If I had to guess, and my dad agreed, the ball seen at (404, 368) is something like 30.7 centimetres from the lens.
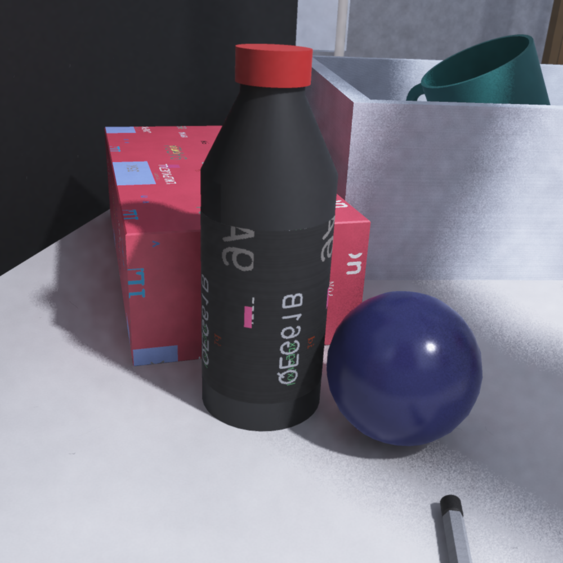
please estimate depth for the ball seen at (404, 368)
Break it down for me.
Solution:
Actual size ≈ 6.4 cm
Edges: (326, 368), (482, 368)
Apparent size = 482 − 326 = 156 px
Focal length ≈ 640 px
Distance = focal length × actual size / apparent size = 640 × 6.4 / 156 = 26.3 cm
